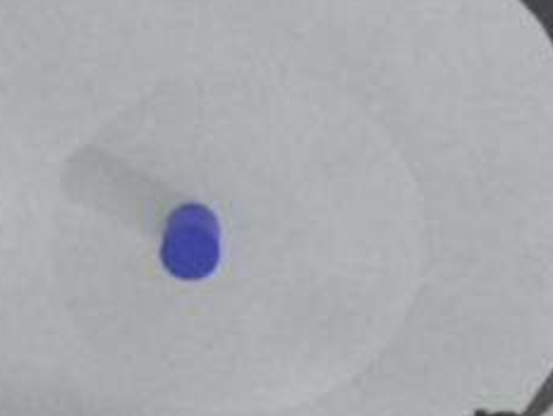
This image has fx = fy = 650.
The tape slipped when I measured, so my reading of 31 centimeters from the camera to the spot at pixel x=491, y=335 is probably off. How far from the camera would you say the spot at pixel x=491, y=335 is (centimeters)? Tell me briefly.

I'd estimate 22.4cm.

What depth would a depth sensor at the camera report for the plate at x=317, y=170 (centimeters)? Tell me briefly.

Looks like 21.1cm.

